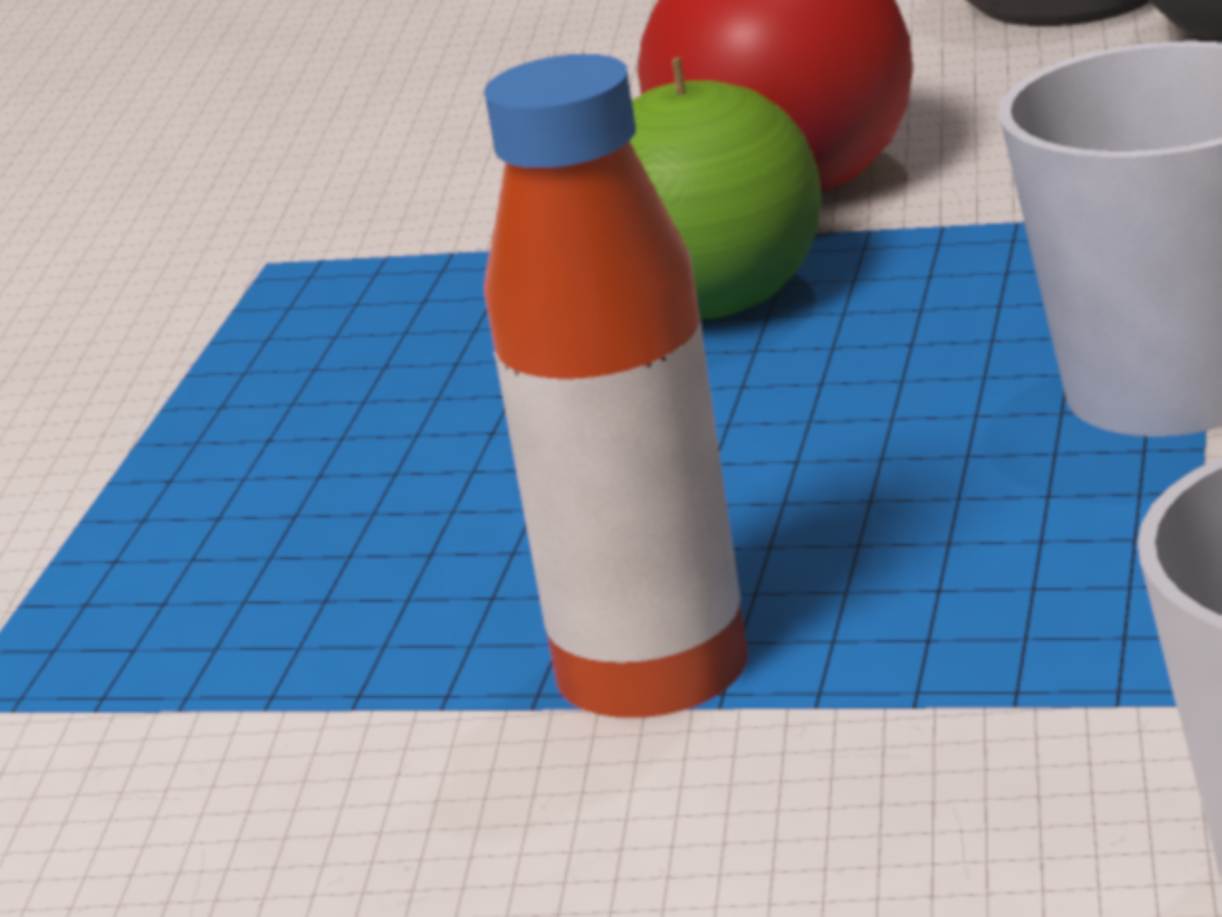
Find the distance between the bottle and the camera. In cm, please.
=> 59.7 centimetres
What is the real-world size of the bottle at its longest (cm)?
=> 14.7 centimetres
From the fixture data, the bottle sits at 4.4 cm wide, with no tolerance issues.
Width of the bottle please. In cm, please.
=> 4.4 centimetres
